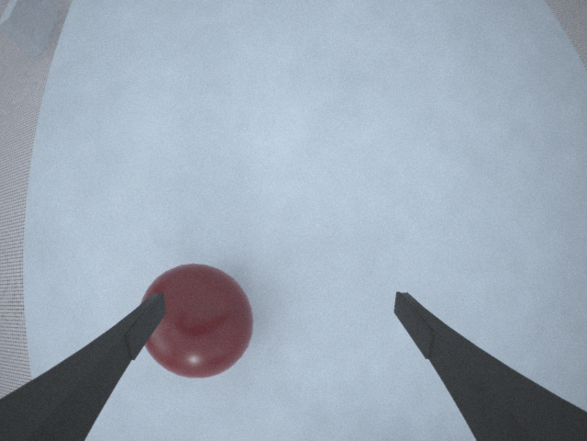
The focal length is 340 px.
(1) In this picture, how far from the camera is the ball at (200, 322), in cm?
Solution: 16.1 centimeters.
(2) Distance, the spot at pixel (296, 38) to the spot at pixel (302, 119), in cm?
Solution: 8.8 centimeters.
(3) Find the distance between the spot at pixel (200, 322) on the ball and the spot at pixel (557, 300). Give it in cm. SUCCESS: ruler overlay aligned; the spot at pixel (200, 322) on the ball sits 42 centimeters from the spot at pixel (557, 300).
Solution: 42 centimeters.
